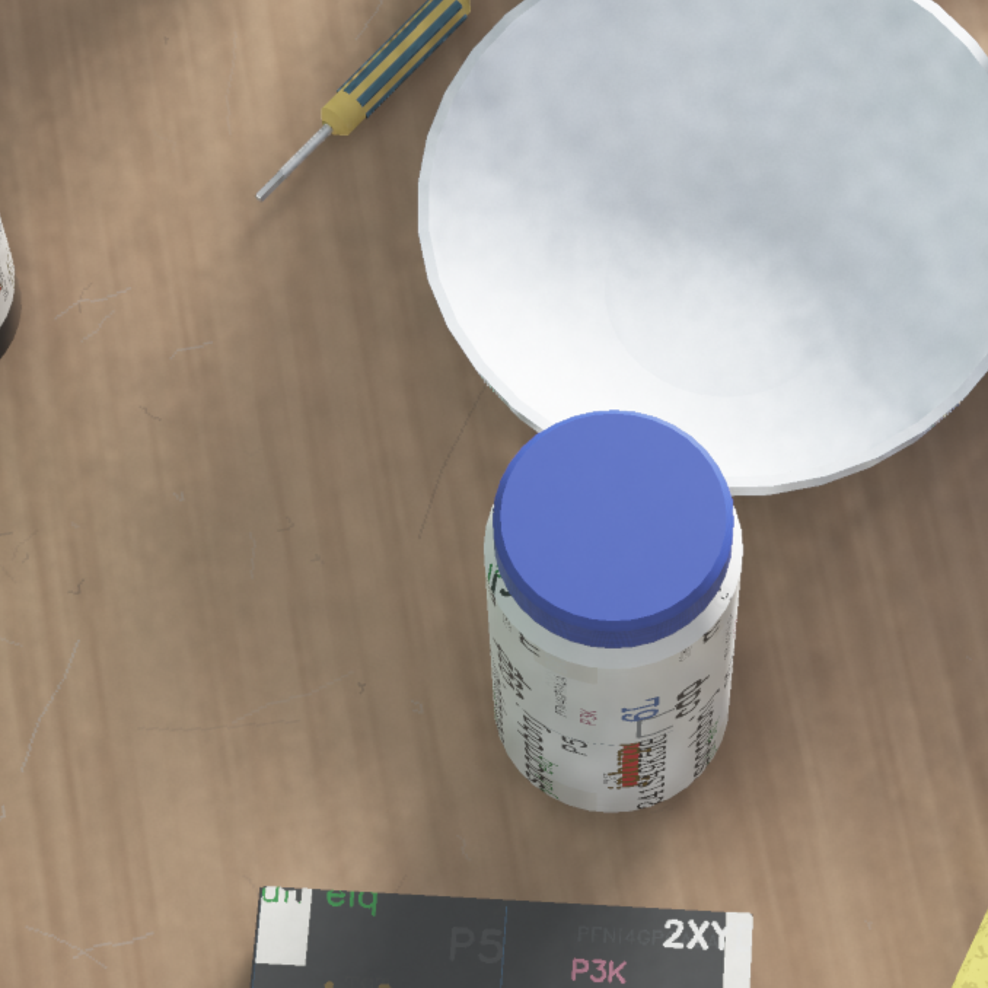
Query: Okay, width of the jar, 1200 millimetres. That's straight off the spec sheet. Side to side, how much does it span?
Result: 1200 millimetres can't be right. It looks like about 61 millimetres.
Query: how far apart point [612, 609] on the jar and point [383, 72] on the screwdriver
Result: about 257 millimetres
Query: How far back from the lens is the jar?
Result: about 949 millimetres
